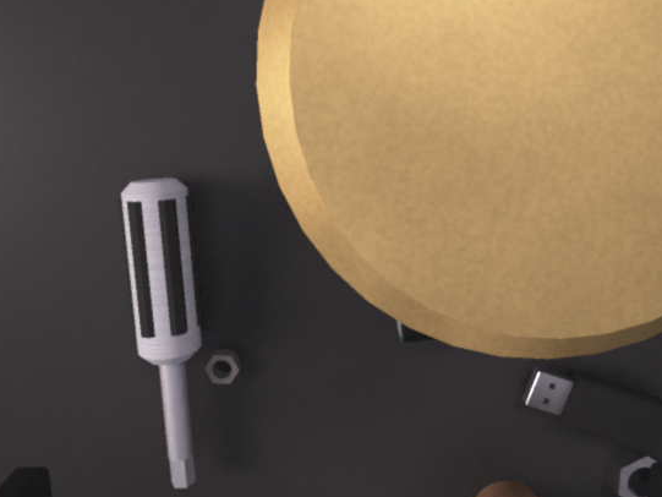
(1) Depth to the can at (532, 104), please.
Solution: 6.1 centimetres
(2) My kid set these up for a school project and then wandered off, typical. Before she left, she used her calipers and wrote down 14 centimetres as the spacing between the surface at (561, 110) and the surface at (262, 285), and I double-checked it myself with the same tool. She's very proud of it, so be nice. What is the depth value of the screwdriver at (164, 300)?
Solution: 17.2 centimetres
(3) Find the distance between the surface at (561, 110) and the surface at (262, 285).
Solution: 14 centimetres
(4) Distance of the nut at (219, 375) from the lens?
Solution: 19.4 centimetres
